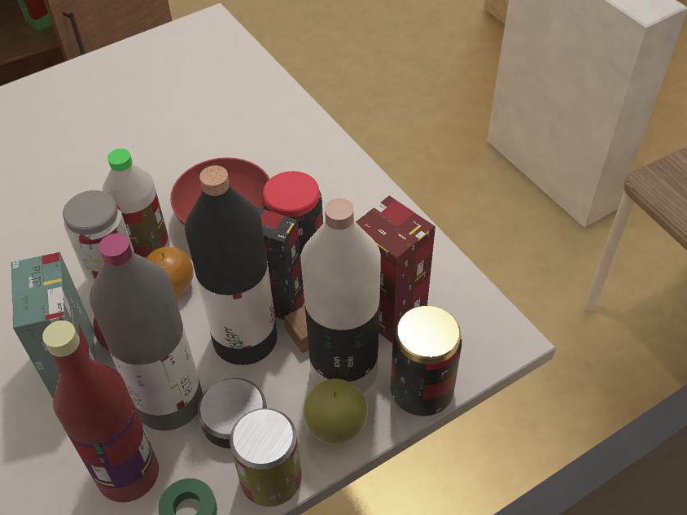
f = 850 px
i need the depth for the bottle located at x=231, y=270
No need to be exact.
Approximately 96 centimetres.

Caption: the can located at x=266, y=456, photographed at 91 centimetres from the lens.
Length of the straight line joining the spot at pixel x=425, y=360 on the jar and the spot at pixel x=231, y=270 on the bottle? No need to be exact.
Approximately 24 centimetres.

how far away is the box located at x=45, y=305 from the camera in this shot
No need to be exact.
Approximately 98 centimetres.

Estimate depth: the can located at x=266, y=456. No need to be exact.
91 centimetres.

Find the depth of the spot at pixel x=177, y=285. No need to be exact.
Approximately 115 centimetres.

